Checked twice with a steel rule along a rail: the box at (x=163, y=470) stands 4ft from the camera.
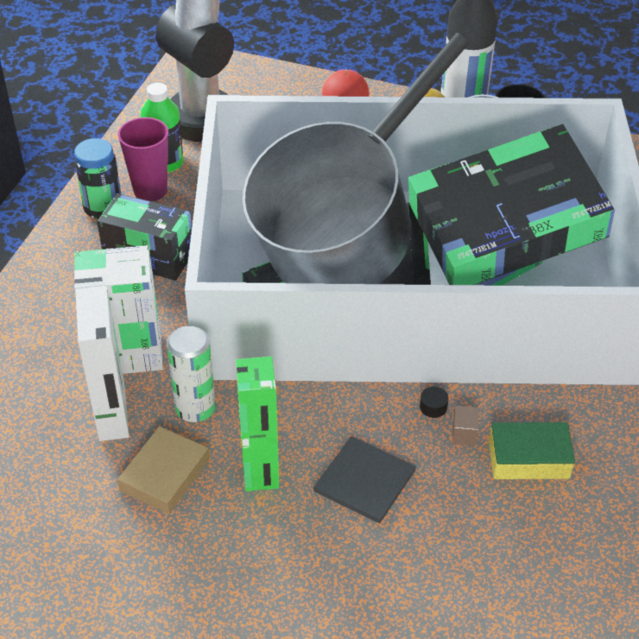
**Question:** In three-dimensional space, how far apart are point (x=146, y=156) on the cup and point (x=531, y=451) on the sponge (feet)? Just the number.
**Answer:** 2

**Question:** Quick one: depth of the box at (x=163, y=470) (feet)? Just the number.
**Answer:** 4

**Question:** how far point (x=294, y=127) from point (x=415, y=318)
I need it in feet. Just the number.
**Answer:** 1.1

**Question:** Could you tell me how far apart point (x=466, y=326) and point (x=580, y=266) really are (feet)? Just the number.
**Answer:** 0.9

